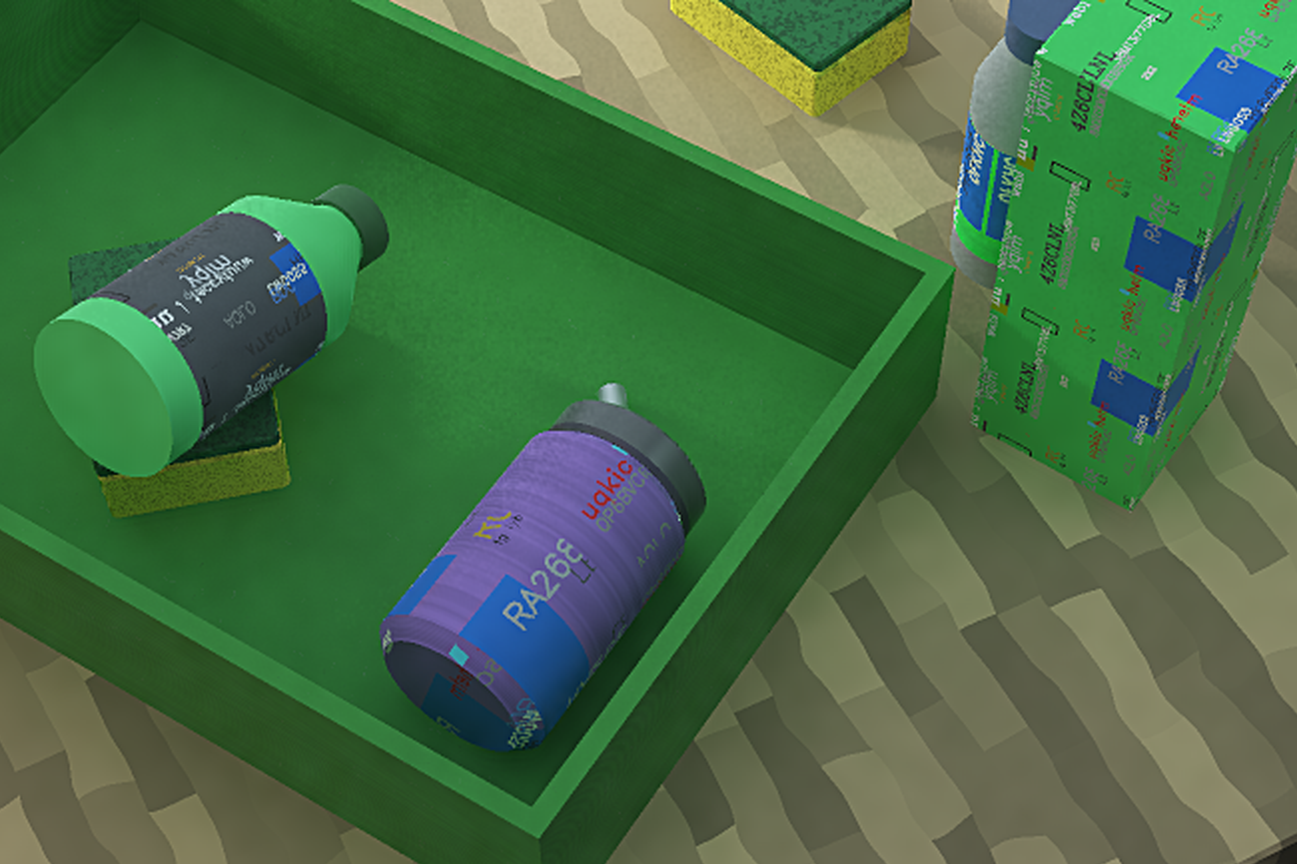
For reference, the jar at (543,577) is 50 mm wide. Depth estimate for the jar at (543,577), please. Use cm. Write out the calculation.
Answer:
Actual size = 5.0 cm (given)
Edges: (471, 512), (621, 634)
Size in the image = sqrt((621 - 471)^2 + (634 - 512)^2) = 193 px
Focal length ≈ 2360 px
Distance = focal length * actual size / size in the image = 2360 * 5.0 / 193 = 61.1 cm
